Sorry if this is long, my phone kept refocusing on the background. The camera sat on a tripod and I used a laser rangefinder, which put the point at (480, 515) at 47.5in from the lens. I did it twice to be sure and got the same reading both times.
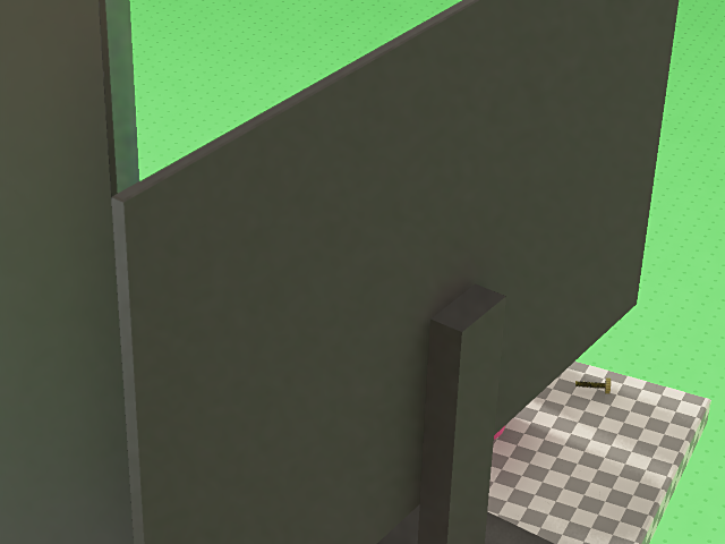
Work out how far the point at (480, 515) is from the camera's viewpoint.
47.5in
